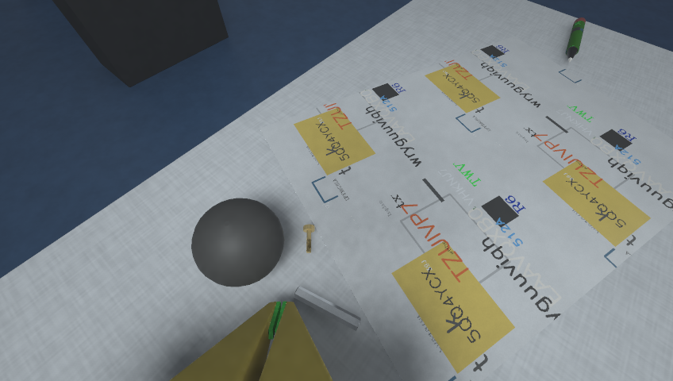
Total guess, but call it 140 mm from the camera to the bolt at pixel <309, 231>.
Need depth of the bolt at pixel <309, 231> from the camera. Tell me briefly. That's 167 mm.
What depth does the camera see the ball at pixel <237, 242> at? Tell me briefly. 122 mm, roughly.
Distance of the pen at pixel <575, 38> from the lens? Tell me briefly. 283 mm from the camera.
